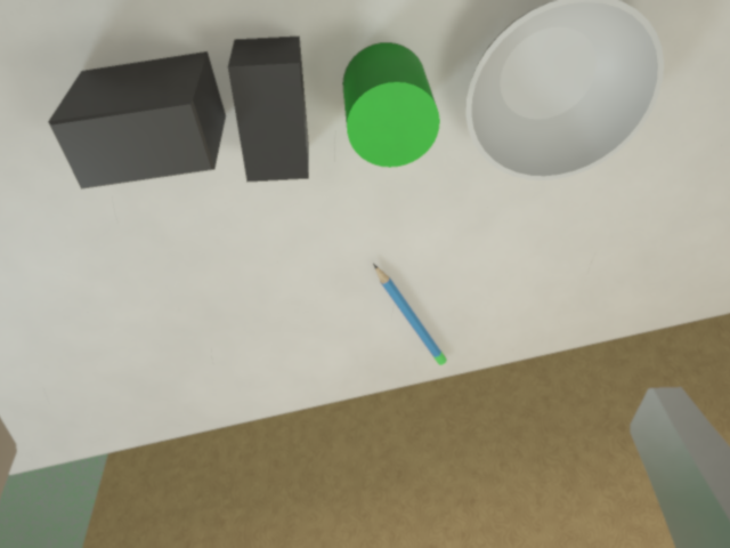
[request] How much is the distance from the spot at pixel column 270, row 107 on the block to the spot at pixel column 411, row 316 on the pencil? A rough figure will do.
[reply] 8 inches.
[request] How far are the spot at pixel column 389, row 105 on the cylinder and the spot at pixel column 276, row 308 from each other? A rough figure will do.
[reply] 8 inches.
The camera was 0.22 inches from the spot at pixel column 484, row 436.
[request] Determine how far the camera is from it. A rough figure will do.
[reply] Roughly 26 inches. The 0.22 inches figure must have the wrong number or unit.
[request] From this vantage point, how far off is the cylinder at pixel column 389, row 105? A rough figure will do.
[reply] 12 inches.
